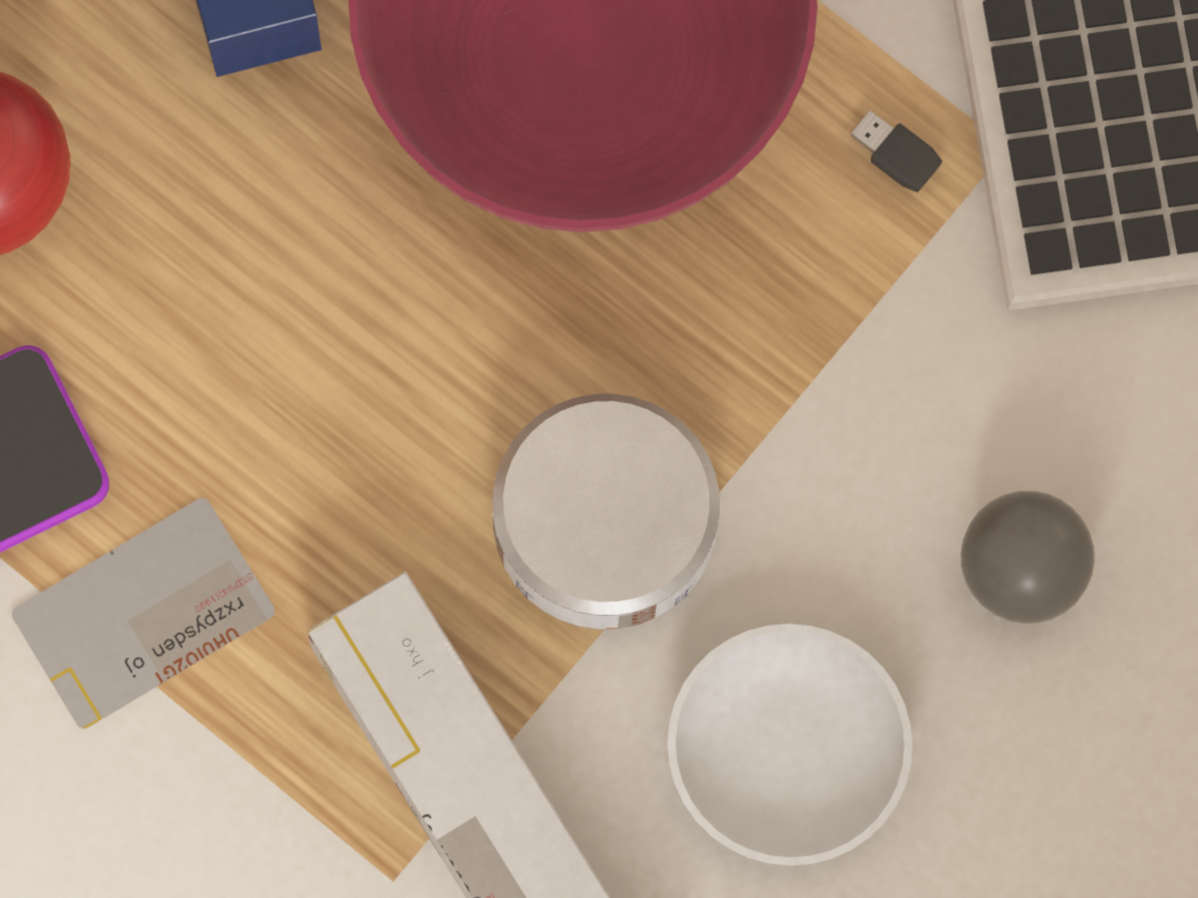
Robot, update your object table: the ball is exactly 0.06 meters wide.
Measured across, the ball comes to 0.06 meters.
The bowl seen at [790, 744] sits 2.04 meters from the camera.
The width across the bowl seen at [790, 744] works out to 0.11 meters.
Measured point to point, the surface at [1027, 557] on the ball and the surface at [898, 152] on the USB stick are 0.22 meters apart.
